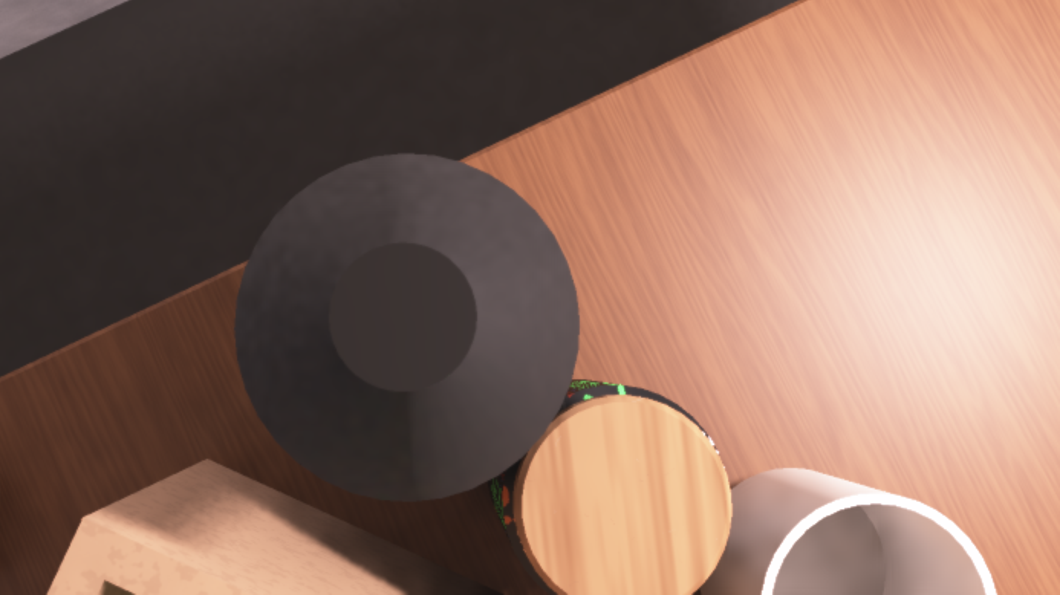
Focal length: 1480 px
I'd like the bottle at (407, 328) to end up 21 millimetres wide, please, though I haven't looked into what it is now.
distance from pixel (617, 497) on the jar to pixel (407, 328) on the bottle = 179 millimetres
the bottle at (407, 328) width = 86 millimetres
